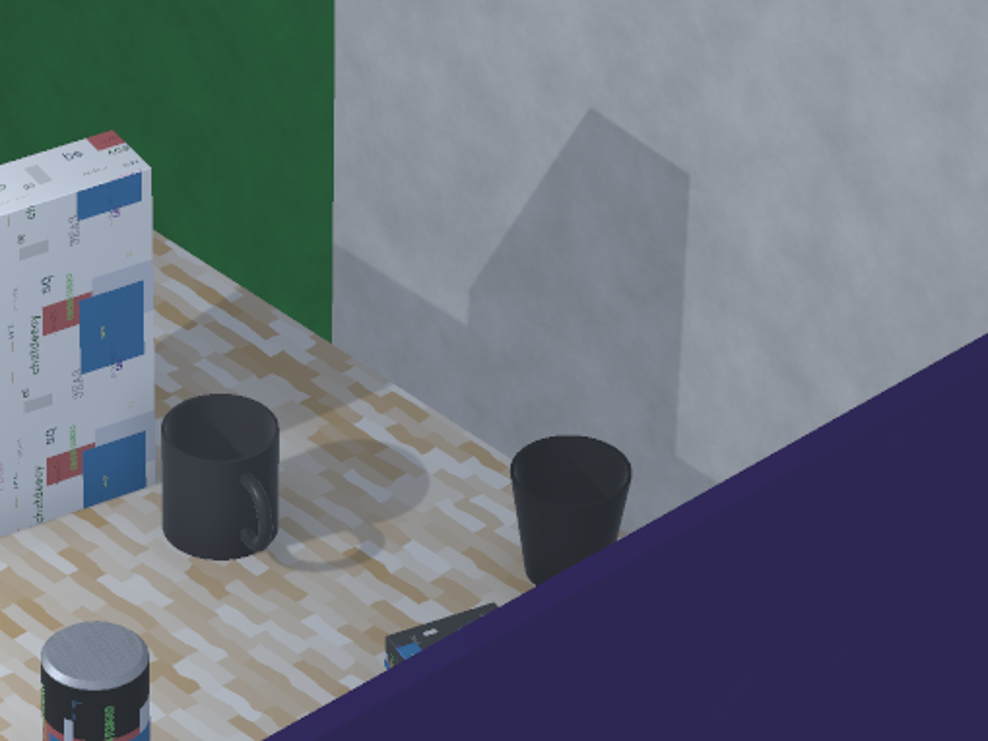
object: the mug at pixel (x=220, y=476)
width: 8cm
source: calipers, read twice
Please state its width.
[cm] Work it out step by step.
Real size ≈ 8.0 cm, as given
No estimate is needed, so the answer is 8.0 cm.
